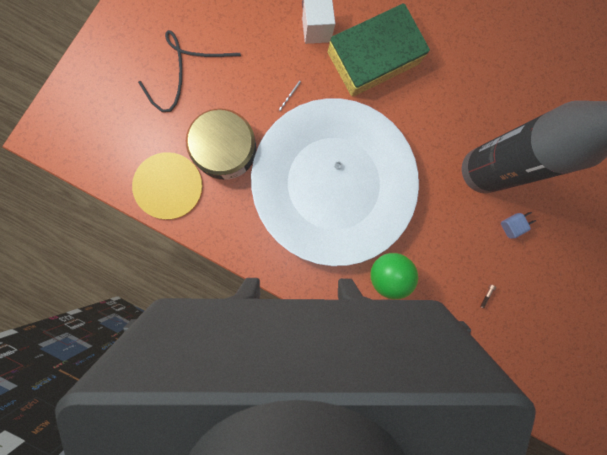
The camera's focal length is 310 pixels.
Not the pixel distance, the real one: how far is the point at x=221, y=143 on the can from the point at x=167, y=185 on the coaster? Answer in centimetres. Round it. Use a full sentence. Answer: The point at x=221, y=143 on the can and the point at x=167, y=185 on the coaster are 9 cm apart.
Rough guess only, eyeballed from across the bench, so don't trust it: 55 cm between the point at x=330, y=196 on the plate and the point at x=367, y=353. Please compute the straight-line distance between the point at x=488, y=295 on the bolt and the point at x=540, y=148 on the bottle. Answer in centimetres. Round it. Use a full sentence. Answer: In the real scene, the point at x=488, y=295 on the bolt and the point at x=540, y=148 on the bottle are separated by 21 cm, point to point.
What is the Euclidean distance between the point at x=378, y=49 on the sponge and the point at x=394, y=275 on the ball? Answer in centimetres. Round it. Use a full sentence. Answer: Going straight from the point at x=378, y=49 on the sponge to the point at x=394, y=275 on the ball covers 30 cm.
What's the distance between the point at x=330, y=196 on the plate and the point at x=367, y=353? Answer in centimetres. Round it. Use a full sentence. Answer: Measured in 3D, the distance from the point at x=330, y=196 on the plate to the point at x=367, y=353 is 35 cm.
